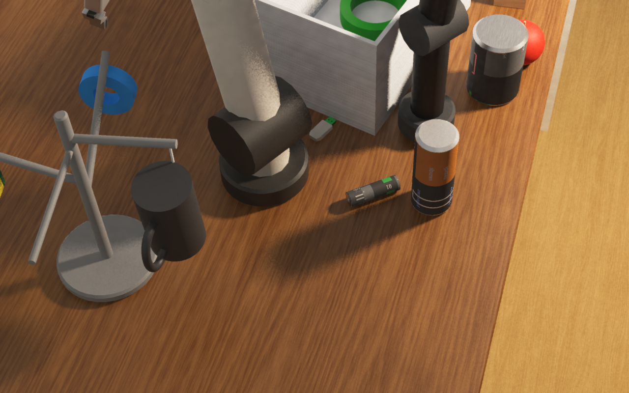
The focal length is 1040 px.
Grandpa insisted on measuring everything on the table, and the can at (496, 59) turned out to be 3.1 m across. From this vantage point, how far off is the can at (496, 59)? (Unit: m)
The camera is 1.38 m from the can at (496, 59).
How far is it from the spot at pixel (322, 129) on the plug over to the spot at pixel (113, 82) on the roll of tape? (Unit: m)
They're about 0.31 m apart.
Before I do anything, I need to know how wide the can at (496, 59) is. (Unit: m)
3.1 m can't be right. It looks like about 0.07 m.
